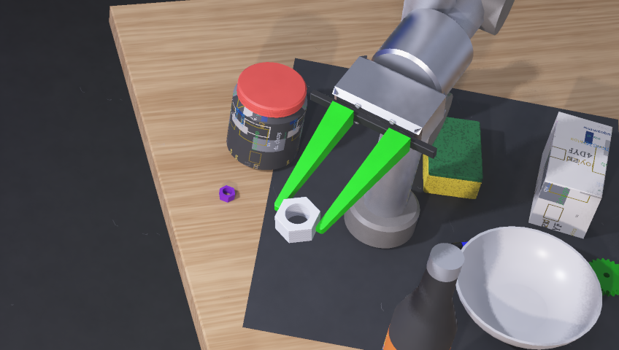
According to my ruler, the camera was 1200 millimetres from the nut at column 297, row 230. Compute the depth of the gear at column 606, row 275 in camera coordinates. around 1651 millimetres
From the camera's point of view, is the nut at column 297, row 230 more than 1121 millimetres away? yes
